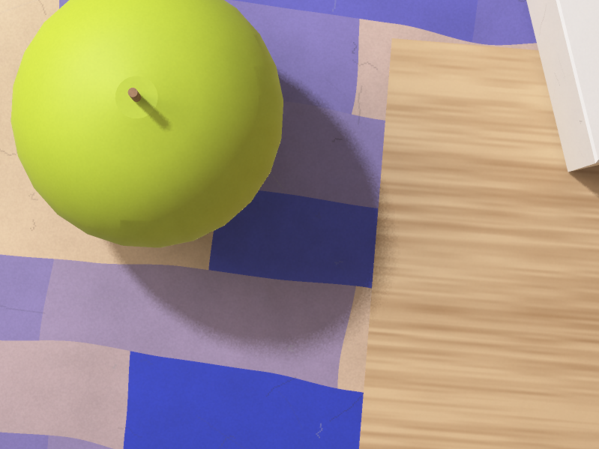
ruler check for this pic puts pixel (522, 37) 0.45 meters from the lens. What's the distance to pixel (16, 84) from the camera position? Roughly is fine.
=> Approximately 0.39 meters
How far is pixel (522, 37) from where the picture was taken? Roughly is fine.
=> 0.45 meters
